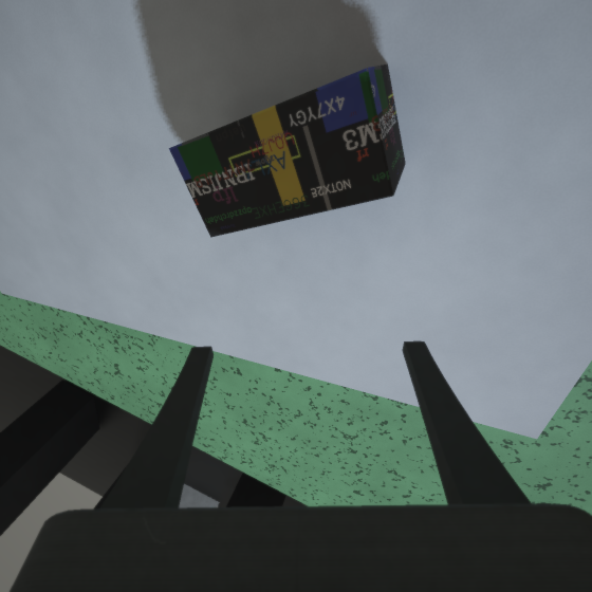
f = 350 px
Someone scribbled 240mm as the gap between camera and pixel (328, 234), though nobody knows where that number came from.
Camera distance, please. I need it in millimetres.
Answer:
Roughly 191 mm.
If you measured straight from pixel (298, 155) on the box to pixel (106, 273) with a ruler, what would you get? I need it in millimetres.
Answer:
approx 216 mm
